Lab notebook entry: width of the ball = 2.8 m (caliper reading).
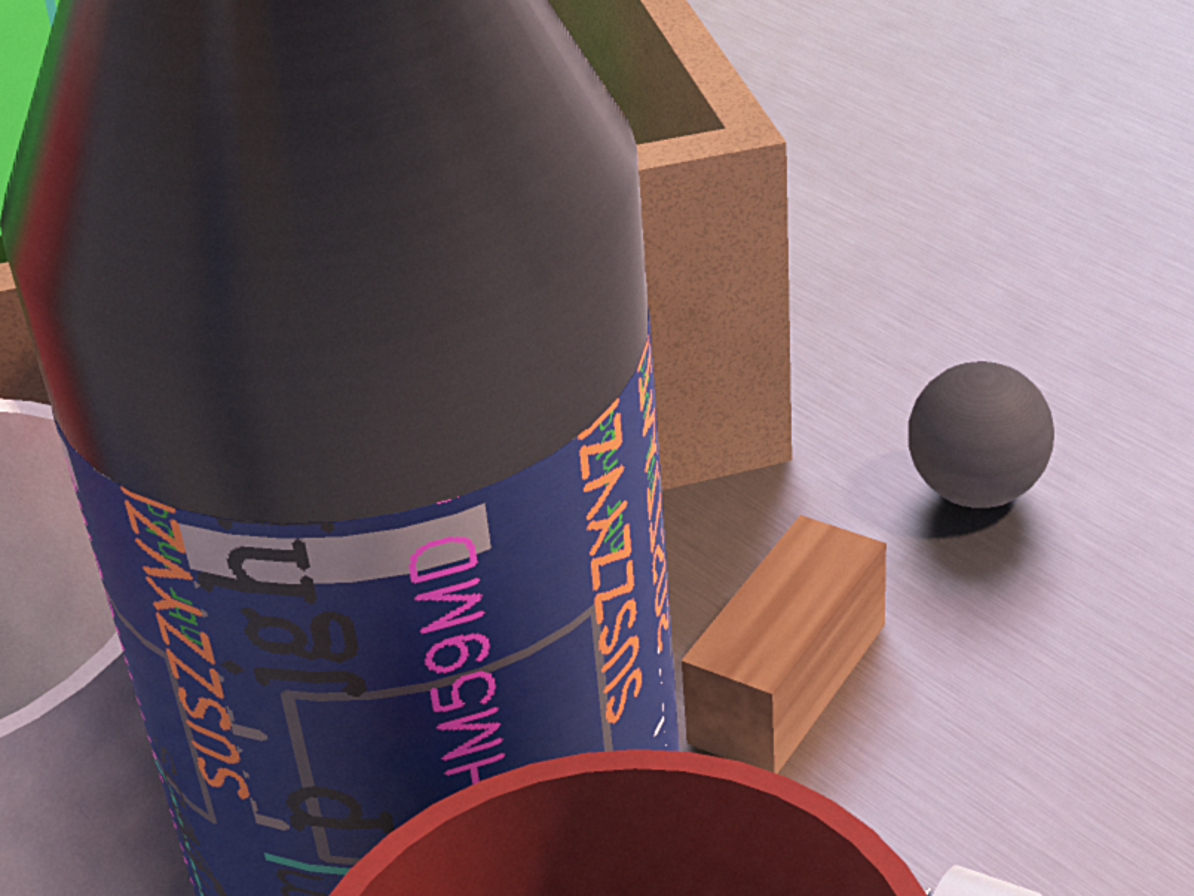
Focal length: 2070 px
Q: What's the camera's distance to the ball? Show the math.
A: 2.8 m can't be right, so I'll go by the picture.
Actual size ≈ 2.8 cm
Edges: (908, 434), (1053, 434)
Size in pixels = 1053 − 908 = 145 px
Distance from the camera = focal length × actual size ÷ size in pixels = 2070 × 2.8 ÷ 145 = 40.0 cm
